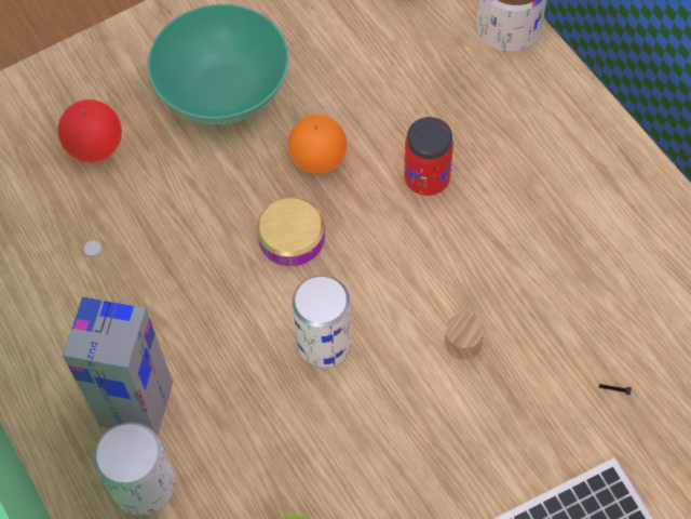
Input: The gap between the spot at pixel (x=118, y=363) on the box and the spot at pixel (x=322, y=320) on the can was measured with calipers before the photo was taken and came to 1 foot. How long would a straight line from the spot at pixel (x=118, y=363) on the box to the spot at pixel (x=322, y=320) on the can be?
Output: It comes to 1 foot.
